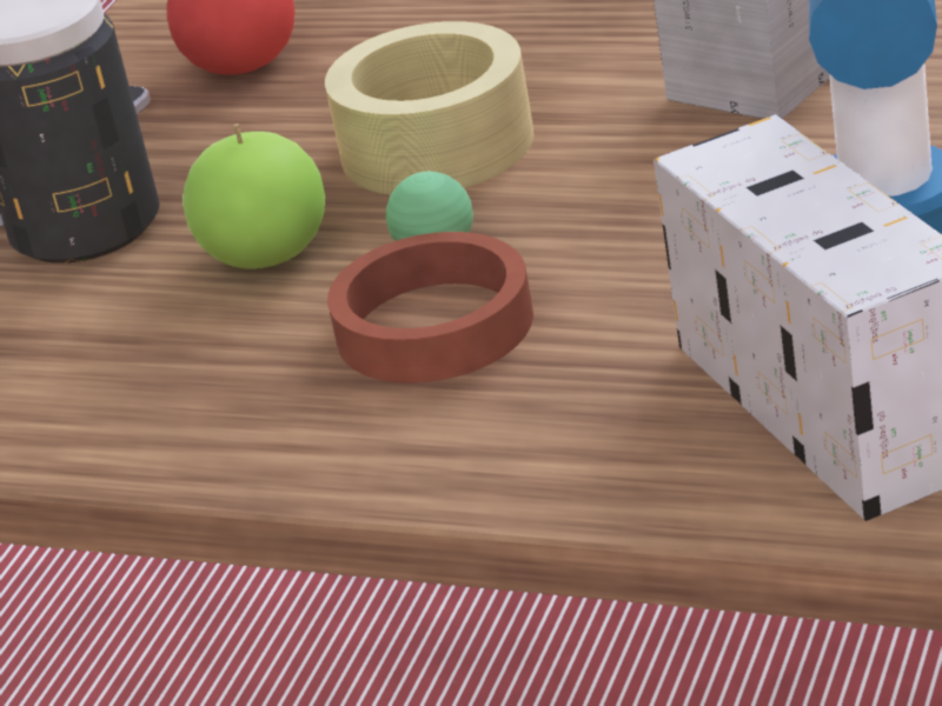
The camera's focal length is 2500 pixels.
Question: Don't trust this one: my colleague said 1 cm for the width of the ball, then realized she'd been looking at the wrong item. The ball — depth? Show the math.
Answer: Physical span ≈ 4.1 cm
Edge pixels: (386, 208), (469, 199)
Span in the image = √((469 - 386)² + (208 - 199)²) = 83 px
Distance from the camera = focal length × physical span / span in the image = 2500 × 4.1 / 83 = 123.5 cm
